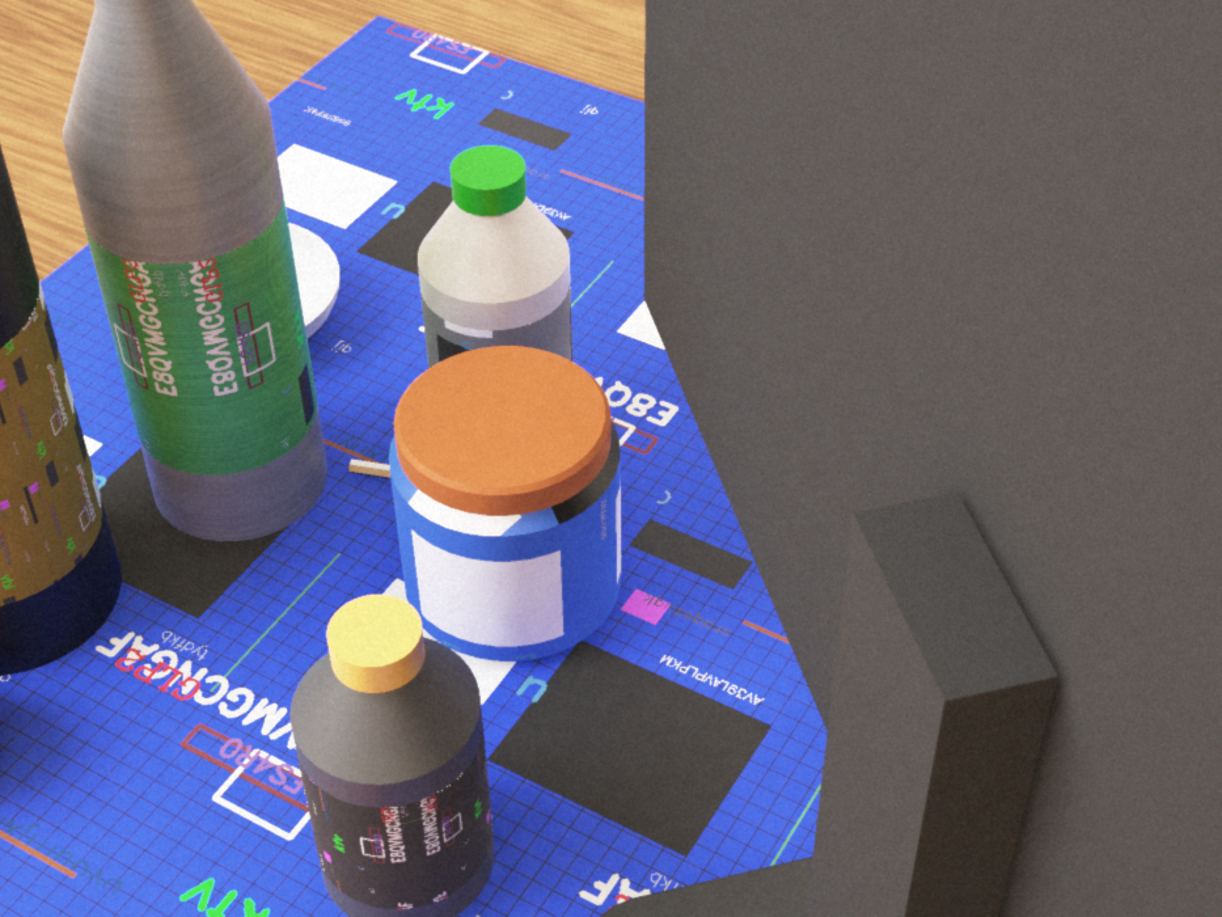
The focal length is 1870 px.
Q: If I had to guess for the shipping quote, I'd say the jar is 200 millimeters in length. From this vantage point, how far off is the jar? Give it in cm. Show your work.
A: Physical size ≈ 12.3 cm
Edges: (504, 346), (504, 660)
Size in the image = 660 − 346 = 314 px
Distance = focal length × physical size / size in the image = 1870 × 12.3 / 314 = 73.3 cm
